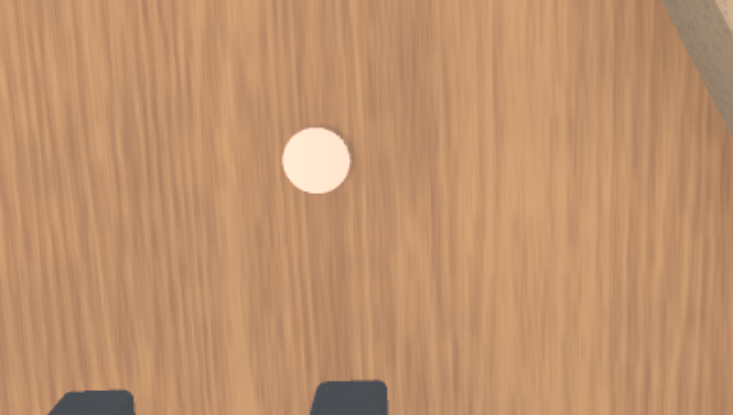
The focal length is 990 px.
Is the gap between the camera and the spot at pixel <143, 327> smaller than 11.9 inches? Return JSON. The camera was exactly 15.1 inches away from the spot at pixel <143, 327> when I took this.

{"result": false}

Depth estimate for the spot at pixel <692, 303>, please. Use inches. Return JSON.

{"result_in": 14.4}

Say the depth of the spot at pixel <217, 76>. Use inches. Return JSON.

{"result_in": 14.1}

